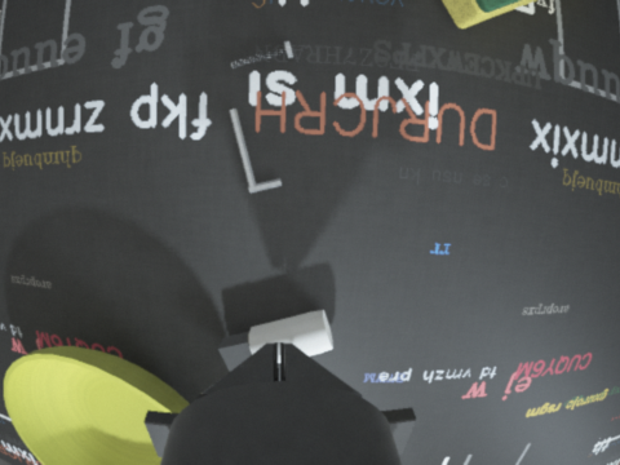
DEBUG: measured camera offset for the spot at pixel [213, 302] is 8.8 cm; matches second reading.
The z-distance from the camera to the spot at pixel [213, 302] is 8.8 cm.
